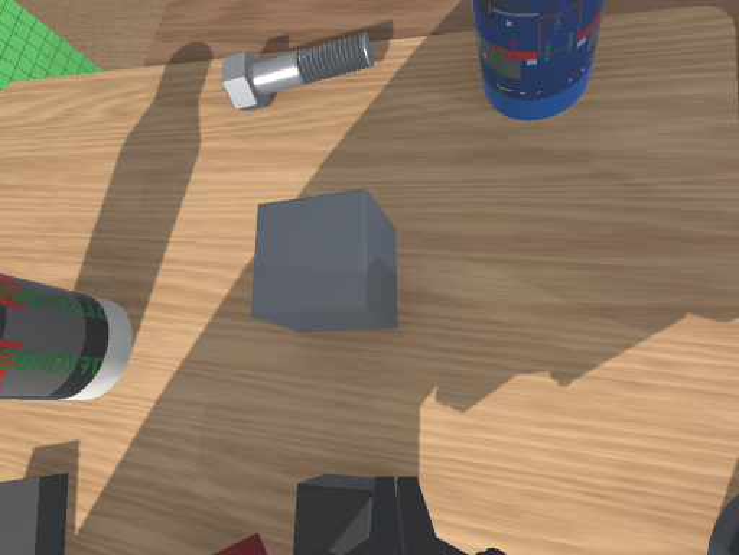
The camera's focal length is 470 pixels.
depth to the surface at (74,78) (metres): 0.31
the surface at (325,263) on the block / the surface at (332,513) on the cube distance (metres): 0.086
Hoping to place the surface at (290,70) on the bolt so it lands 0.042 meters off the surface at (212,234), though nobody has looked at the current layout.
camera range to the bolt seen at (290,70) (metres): 0.23
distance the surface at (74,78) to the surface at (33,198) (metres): 0.085
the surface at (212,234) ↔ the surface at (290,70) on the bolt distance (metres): 0.091
